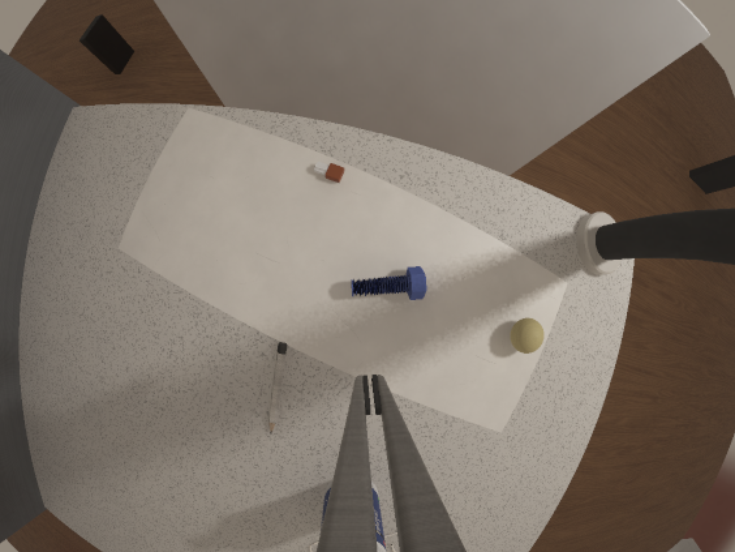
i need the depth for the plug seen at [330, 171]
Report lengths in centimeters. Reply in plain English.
The plug seen at [330, 171] has a depth from the camera of 33.6 cm.

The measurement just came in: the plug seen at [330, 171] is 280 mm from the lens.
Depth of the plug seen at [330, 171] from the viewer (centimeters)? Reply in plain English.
Relative to the camera, the plug seen at [330, 171] sits at a depth of 28 cm.

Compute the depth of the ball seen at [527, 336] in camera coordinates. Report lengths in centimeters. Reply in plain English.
In camera coordinates, the ball seen at [527, 336] has a depth of 26.2 cm.

